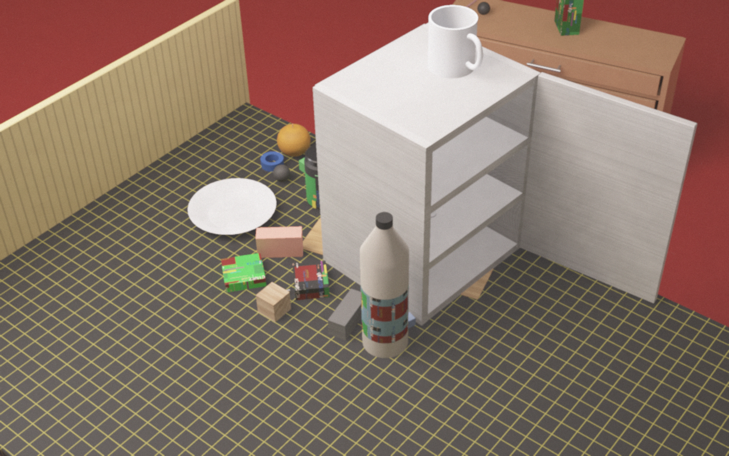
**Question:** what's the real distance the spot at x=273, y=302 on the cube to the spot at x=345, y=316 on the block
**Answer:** 0.15 m

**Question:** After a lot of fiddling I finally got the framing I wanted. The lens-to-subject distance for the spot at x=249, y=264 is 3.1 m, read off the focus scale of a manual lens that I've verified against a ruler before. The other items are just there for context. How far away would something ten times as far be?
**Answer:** 31 m

